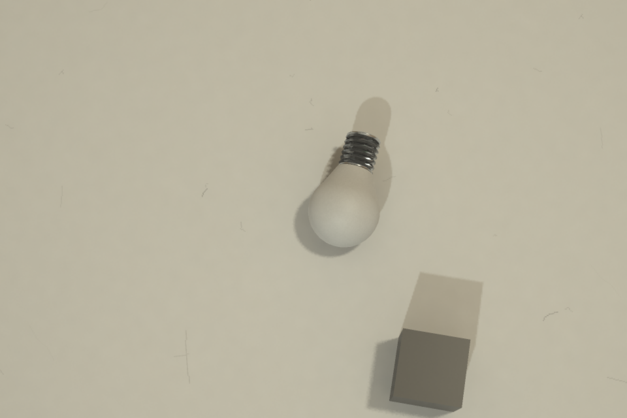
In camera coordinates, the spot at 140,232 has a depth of 44.1 cm.
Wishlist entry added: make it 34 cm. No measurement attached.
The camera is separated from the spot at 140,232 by 44.1 cm.
